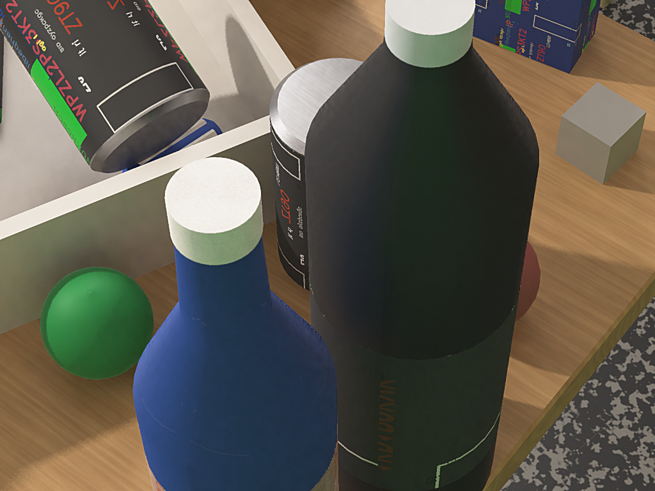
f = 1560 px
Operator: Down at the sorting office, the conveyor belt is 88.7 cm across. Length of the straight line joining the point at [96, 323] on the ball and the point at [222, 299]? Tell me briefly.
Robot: 26.1 cm
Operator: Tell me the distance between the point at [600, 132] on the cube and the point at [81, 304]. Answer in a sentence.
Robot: The distance is about 29.6 cm.
